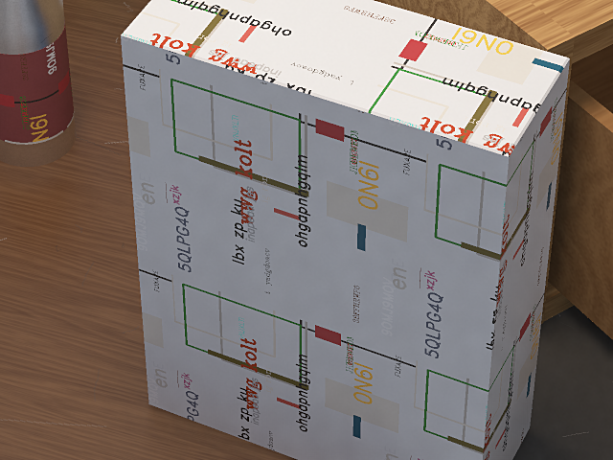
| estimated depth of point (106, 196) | 1.056 metres |
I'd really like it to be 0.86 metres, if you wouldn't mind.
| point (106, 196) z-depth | 1.056 metres |
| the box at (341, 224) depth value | 0.825 metres |
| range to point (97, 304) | 1.003 metres |
